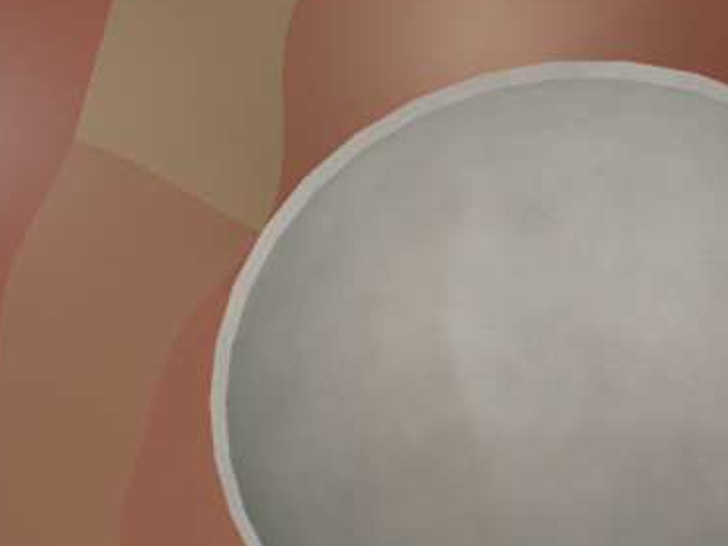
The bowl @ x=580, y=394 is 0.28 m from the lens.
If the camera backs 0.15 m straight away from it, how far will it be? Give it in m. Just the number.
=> 0.43
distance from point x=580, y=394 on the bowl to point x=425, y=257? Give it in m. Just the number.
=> 0.061
